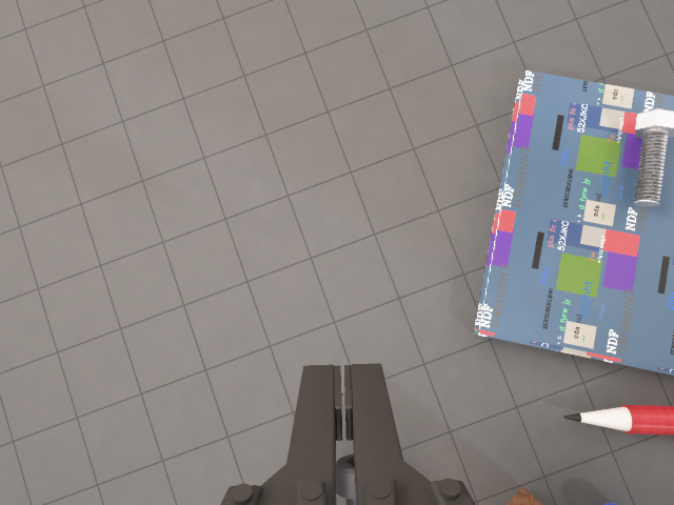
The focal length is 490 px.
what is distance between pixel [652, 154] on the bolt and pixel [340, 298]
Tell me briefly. My estimate is 15.3 centimetres.
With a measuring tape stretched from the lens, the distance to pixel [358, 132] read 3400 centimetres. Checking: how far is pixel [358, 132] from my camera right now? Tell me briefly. I think there's been a mix-up: it looks like 24.6 centimetres, not 3400 centimetres.
